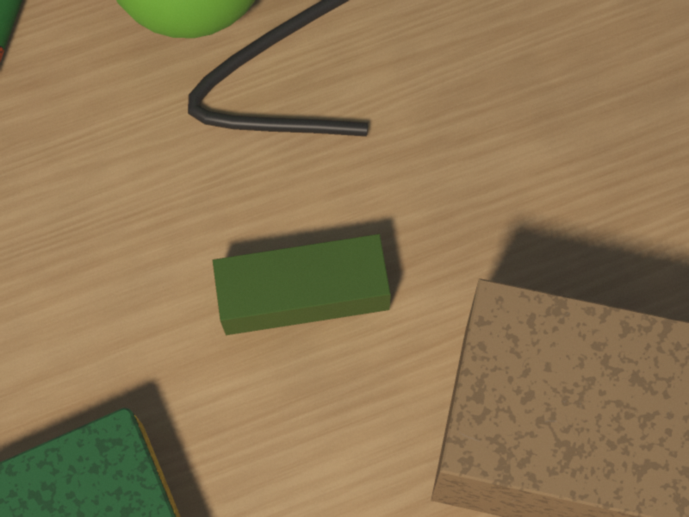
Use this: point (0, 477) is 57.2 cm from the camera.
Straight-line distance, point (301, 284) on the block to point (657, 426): 18.1 cm.
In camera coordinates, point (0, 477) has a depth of 57.2 cm.
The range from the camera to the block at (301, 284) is 60.7 cm.
